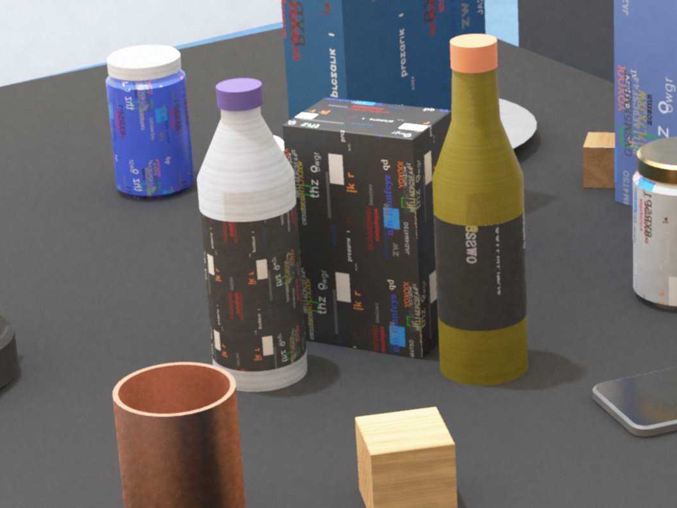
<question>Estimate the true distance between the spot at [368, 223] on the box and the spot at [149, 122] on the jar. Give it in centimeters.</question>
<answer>Approx. 37 centimeters.</answer>
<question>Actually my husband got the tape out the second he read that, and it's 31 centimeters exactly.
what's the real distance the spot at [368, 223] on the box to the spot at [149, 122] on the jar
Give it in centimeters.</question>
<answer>31 centimeters.</answer>
